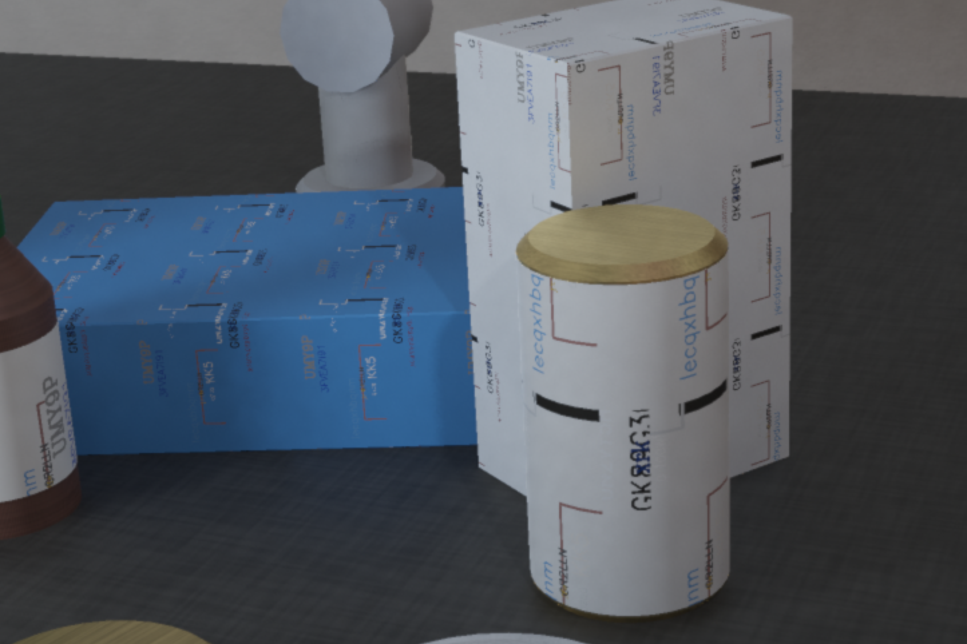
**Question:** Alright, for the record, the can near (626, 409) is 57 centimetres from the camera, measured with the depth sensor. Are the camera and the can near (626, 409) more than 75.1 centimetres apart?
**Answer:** nope

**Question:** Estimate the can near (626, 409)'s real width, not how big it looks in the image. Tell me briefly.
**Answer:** 6.4 centimetres wide.

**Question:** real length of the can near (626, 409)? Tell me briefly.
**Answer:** 13.2 centimetres end to end.

